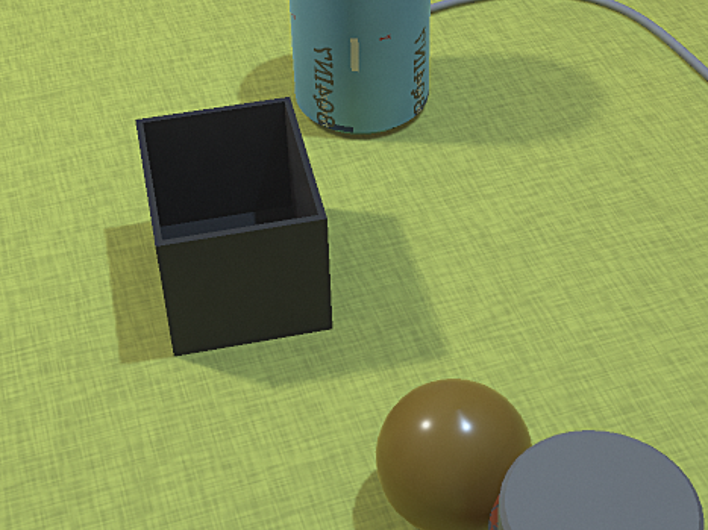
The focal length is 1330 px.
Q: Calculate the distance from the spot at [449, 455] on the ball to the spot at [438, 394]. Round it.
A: 3 cm
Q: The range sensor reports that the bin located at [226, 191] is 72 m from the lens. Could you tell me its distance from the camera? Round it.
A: I think there's been a mix-up: it looks like 72 cm, not 72 m.
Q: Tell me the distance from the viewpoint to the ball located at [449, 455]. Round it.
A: 54 cm
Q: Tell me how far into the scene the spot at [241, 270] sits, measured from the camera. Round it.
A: 63 cm
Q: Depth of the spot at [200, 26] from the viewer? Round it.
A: 88 cm
